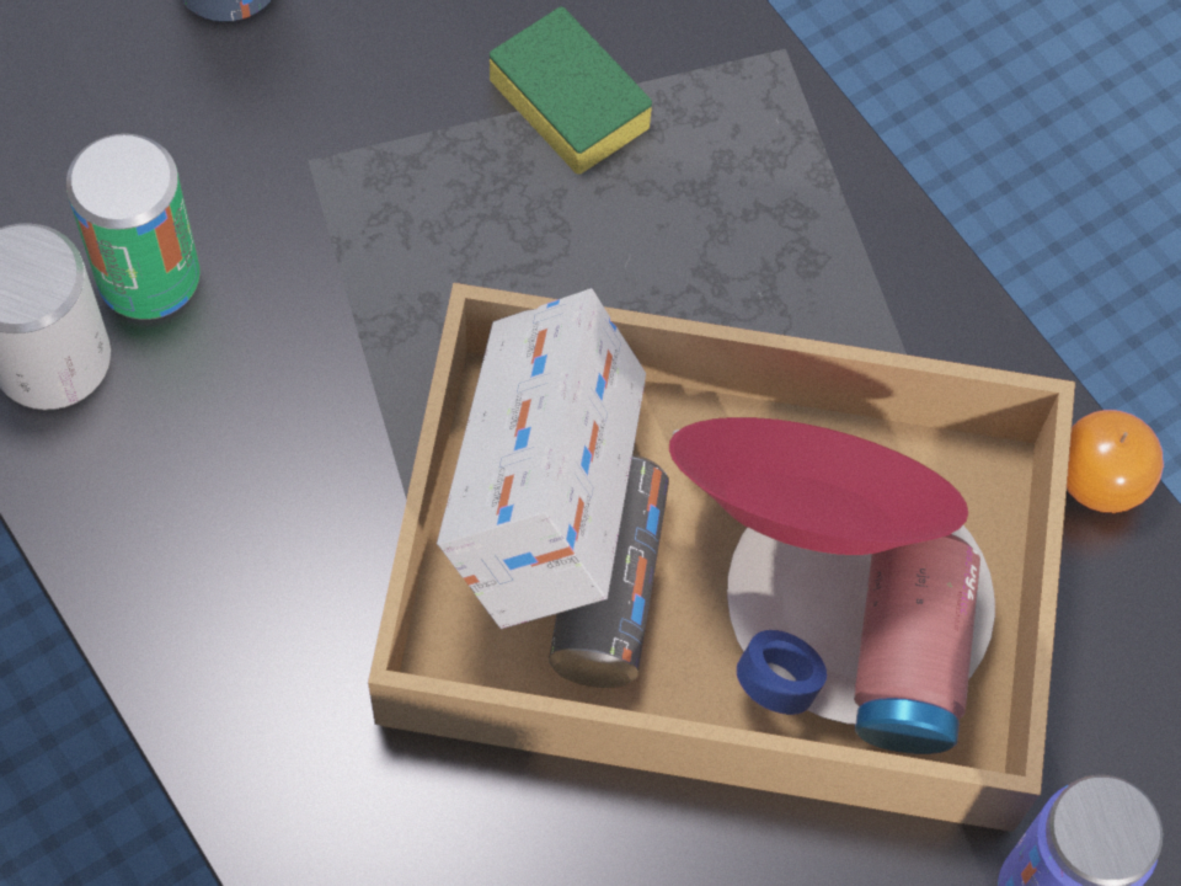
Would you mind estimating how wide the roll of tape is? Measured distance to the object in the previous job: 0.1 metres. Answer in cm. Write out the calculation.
Depth: about 135.5 cm
Opposite edges: (744, 650), (817, 694)
Size in the image = sqrt((817 - 744)^2 + (694 - 650)^2) = 85 px
Focal length: about 2350 px
Physical size = depth * size in the image / focal length = 135.5 * 85 / 2350 = 4.9 cm
